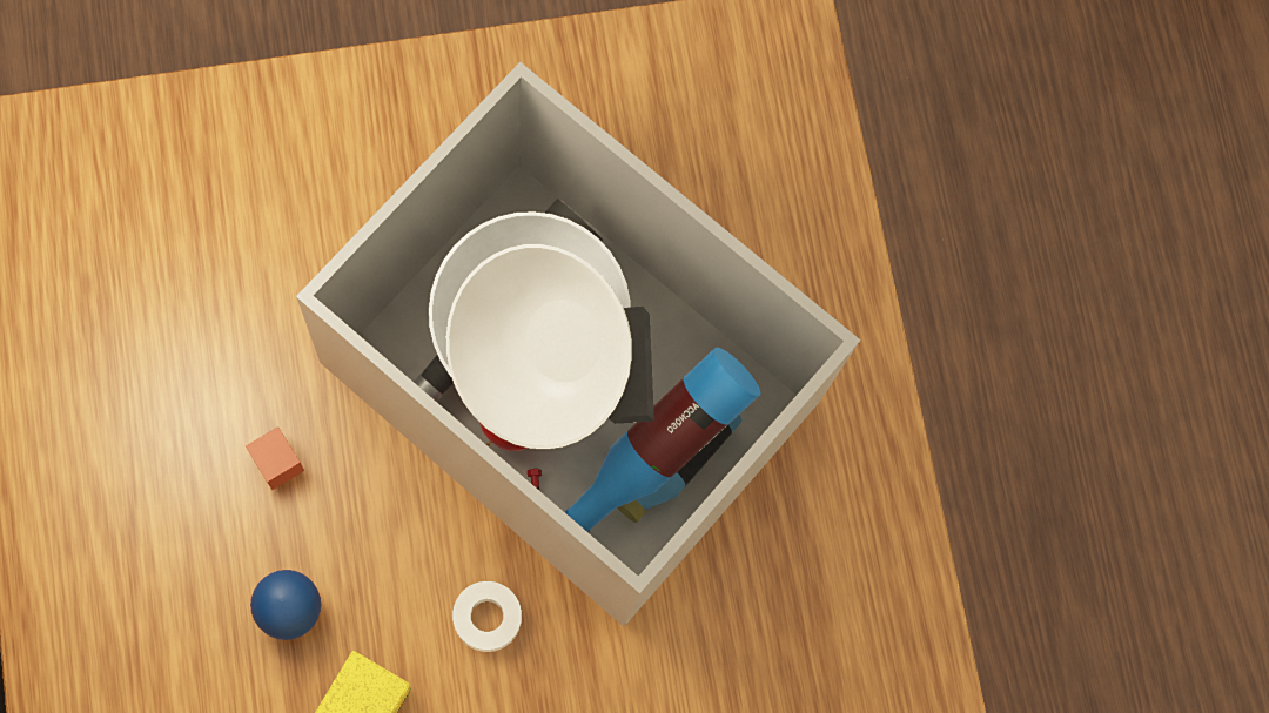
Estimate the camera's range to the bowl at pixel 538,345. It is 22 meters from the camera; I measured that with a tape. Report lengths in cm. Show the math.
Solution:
22 meters can't be right, so I'll go by the picture.
Real span ≈ 17.6 cm
Opposite edges: (468, 276), (608, 415)
Apparent span = √((608 - 468)² + (415 - 276)²) = 197 px
Focal length ≈ 1860 px
Distance from the camera = focal length · real span / apparent span = 1860 · 17.6 / 197 = 166.2 cm
